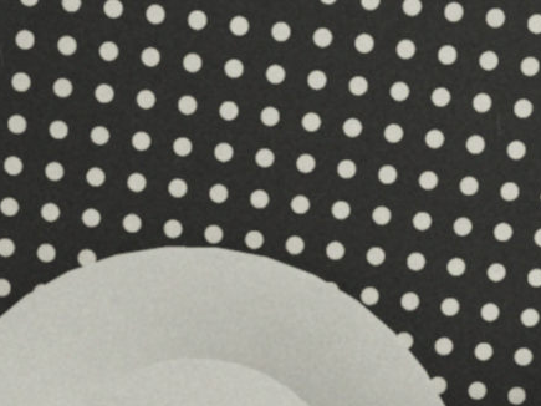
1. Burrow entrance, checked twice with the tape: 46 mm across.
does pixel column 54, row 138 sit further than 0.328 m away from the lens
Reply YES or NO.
NO
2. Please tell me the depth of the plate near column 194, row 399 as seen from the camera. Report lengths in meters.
0.246 m
